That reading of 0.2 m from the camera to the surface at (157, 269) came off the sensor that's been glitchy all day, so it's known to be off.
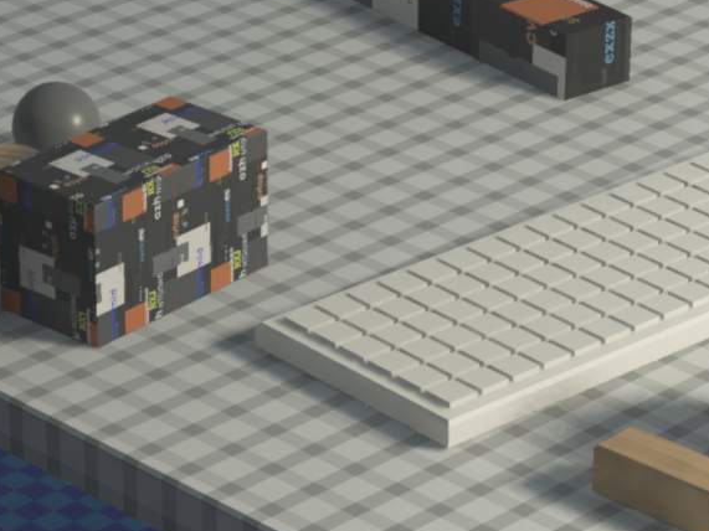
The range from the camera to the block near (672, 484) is 1.6 m.
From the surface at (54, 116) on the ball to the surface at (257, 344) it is 0.2 m.
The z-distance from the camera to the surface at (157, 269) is 1.7 m.
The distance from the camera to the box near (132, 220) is 1.7 m.
